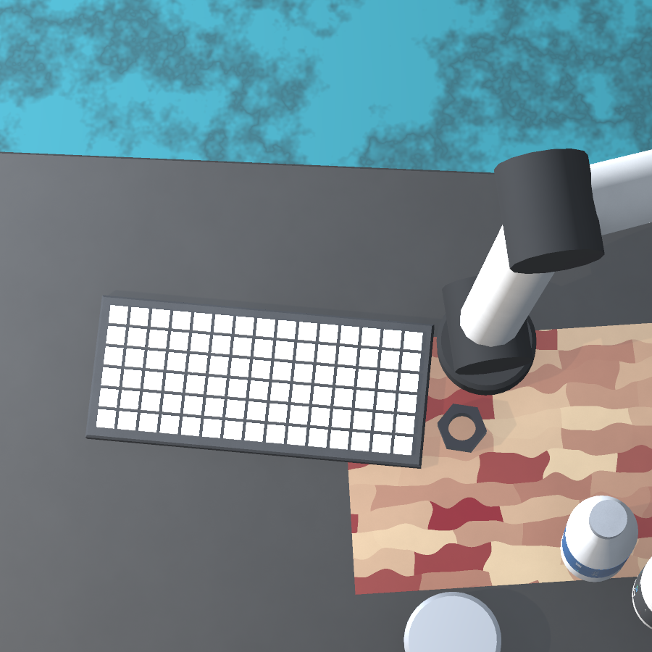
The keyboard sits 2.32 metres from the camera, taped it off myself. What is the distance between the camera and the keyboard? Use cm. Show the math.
Distance = 232.0 cm (your figure)
Answer: 232.0 cm
